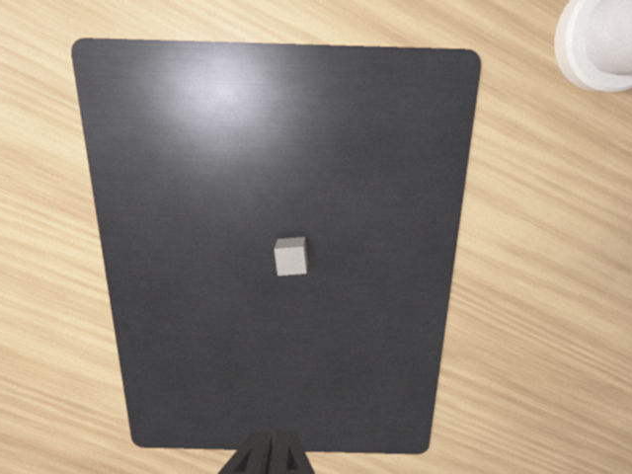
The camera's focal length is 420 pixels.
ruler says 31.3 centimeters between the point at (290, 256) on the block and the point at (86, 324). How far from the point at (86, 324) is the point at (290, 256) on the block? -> 31.3 centimeters.
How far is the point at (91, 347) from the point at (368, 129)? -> 48.3 centimeters.
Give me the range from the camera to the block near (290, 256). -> 51.2 centimeters.
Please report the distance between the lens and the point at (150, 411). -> 63.8 centimeters.
